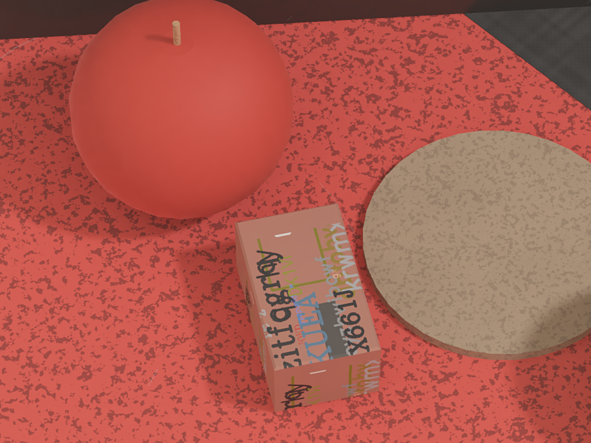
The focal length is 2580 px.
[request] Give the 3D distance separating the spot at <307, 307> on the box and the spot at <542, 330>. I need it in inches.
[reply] About 3 in, straight-line.
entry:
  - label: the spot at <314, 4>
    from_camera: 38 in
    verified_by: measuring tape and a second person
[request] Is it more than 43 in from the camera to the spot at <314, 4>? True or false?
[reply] False
